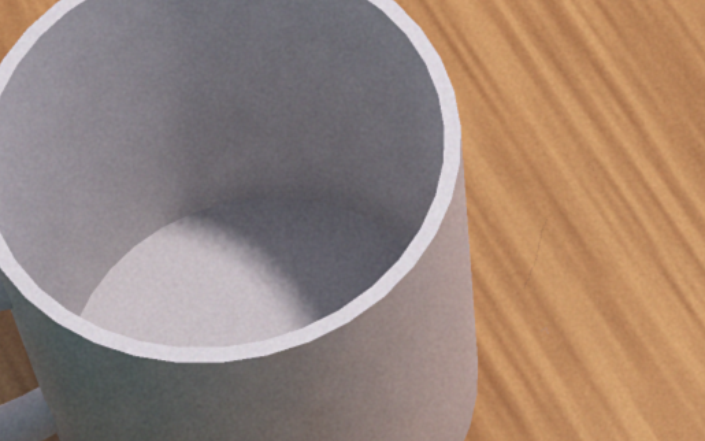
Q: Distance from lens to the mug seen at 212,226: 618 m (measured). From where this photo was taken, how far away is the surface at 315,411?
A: The surface at 315,411 sits about 522 millimeters away.
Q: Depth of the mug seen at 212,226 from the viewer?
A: I think there's been a mix-up: it looks like 618 millimeters, not 618 m.
